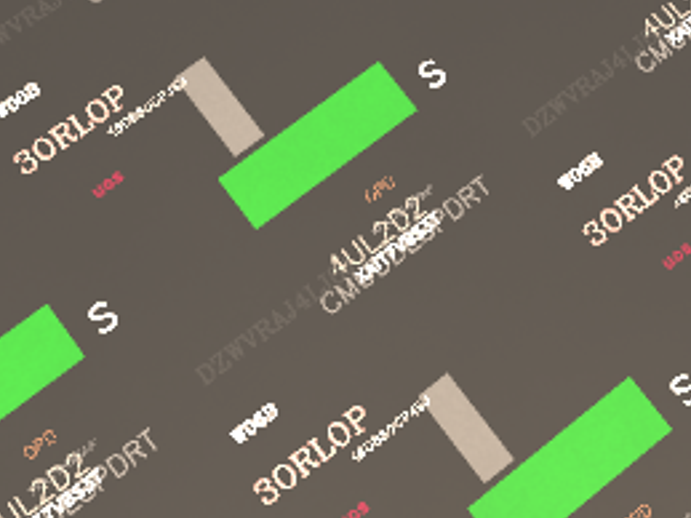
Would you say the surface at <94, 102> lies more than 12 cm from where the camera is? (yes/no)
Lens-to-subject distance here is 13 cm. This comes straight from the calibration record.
yes
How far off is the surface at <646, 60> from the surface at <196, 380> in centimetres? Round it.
6
